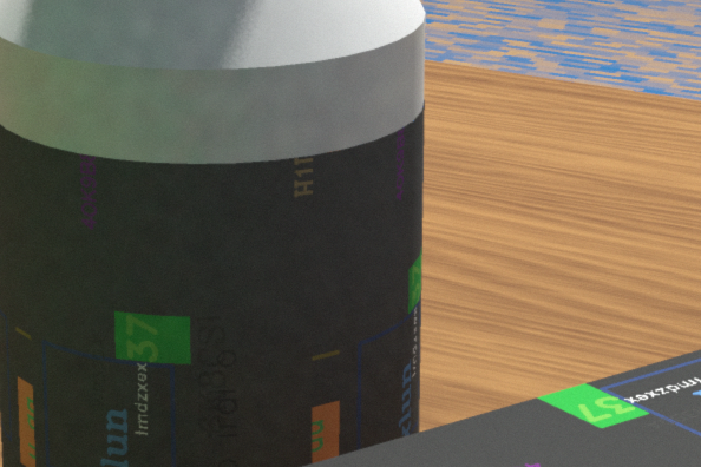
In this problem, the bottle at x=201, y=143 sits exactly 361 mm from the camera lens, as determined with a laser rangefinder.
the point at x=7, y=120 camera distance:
376 mm.
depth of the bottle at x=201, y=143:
361 mm.
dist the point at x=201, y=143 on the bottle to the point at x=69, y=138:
20 mm.
